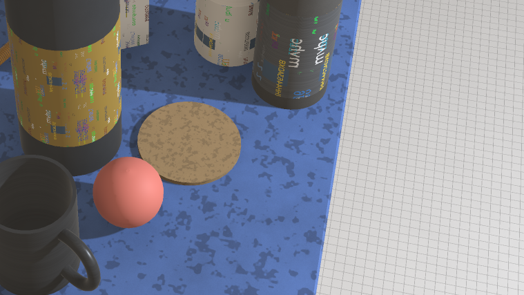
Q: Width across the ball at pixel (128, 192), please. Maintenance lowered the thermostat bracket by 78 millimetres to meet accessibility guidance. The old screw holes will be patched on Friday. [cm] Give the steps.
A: Distance from the camera ≈ 93.1 cm
Opposite edges: (92, 192), (163, 192)
Size in the image = 163 - 92 = 71 px
Focal length ≈ 1180 px
Physical size = distance from the camera · size in the image / focal length = 93.1 · 71 / 1180 = 5.6 cm
